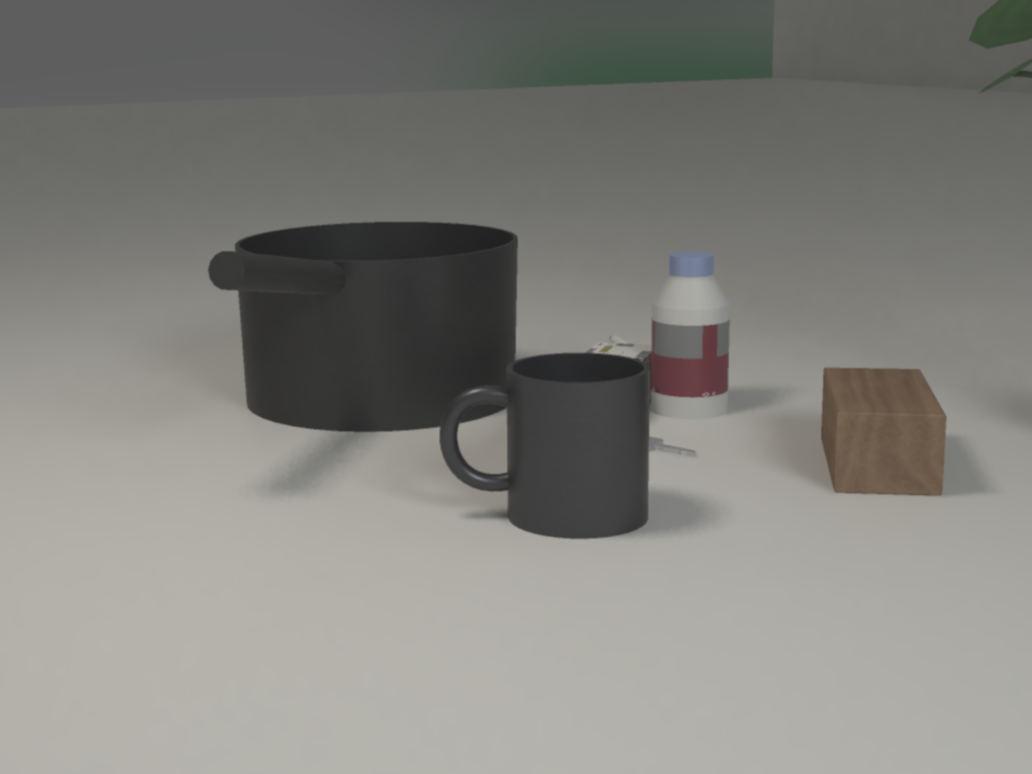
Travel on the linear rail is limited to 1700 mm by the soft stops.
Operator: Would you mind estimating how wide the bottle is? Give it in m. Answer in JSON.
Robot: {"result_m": 0.051}
